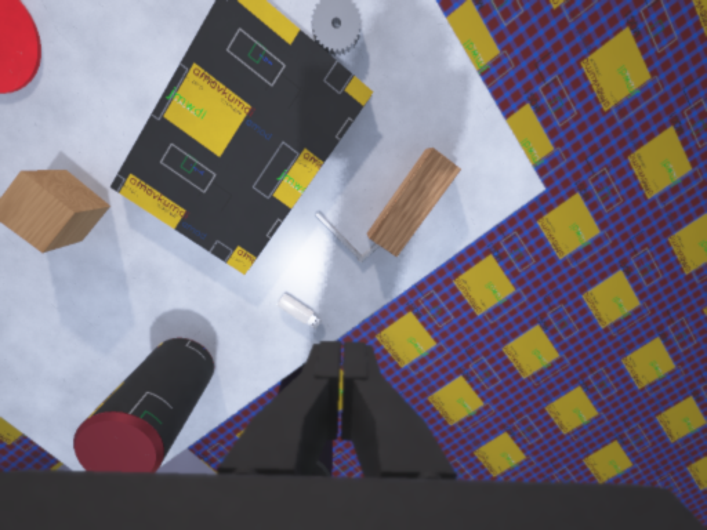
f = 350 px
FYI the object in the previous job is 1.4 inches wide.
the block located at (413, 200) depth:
12.2 inches
